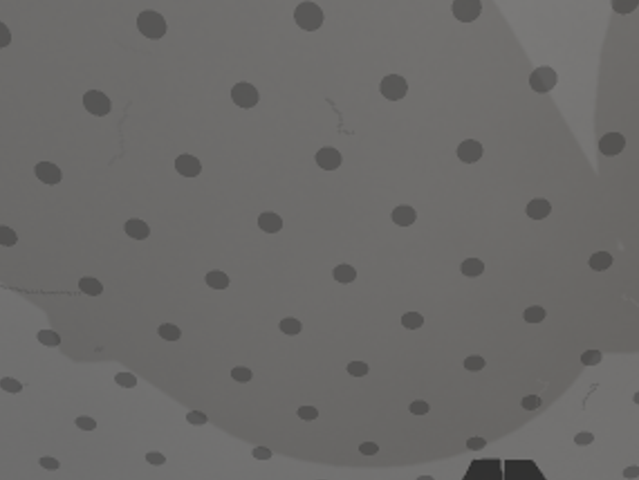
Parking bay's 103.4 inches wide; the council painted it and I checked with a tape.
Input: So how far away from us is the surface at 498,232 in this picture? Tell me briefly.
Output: The range from the camera to the surface at 498,232 is 3.9 inches.
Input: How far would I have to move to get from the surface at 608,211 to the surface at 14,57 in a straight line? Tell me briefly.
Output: From the surface at 608,211 to the surface at 14,57 it is 2.9 inches.
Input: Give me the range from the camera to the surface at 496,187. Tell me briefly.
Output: The surface at 496,187 has a depth from the camera of 3.7 inches.
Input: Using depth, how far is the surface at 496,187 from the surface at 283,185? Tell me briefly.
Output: Taking depth into account, the surface at 496,187 and the surface at 283,185 are 1.1 inches apart.
